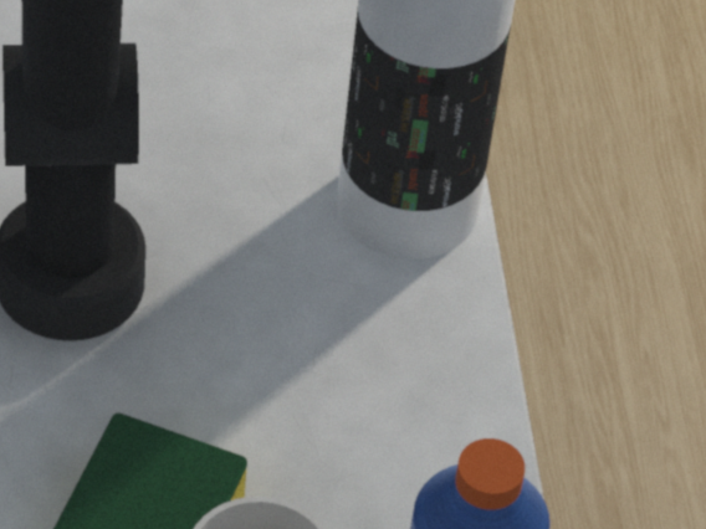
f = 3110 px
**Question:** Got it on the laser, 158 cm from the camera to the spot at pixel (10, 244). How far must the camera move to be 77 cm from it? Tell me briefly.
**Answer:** Going by the figure you gave, it's 81 cm.

